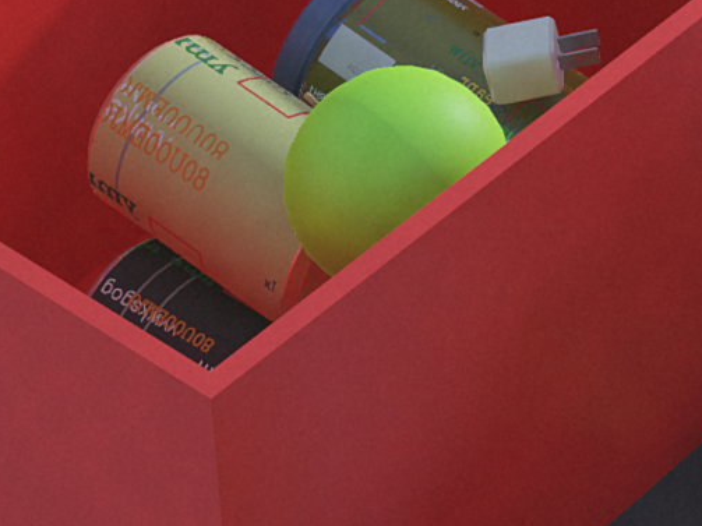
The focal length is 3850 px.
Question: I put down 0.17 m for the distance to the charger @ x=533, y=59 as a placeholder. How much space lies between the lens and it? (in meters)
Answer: 1.43 m

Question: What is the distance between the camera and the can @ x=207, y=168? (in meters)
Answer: 1.42 m

